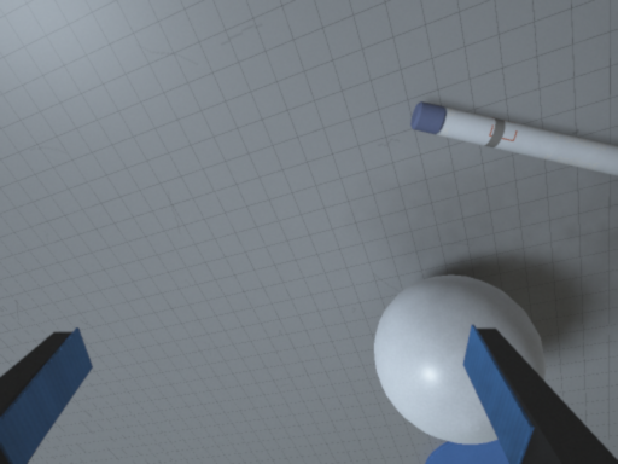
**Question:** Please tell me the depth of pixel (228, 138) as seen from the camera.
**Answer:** approximately 16 centimeters

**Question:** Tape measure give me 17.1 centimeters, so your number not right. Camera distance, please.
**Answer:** 17.1 centimeters

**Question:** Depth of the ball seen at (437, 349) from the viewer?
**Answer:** approximately 14.4 centimeters

